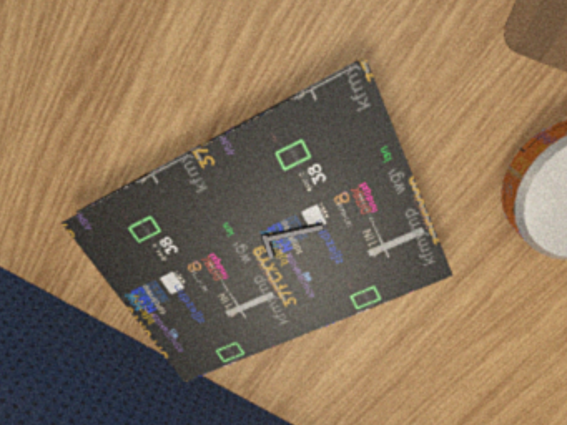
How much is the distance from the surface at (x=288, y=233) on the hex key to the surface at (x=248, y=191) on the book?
3.7 centimetres
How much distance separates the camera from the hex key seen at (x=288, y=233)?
31.6 centimetres
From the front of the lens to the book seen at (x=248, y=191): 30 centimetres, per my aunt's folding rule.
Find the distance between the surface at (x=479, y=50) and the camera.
28.5 centimetres
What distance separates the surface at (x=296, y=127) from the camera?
28.5 centimetres
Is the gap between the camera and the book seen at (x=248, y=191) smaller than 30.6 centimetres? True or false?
true
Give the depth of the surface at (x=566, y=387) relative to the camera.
35.8 centimetres
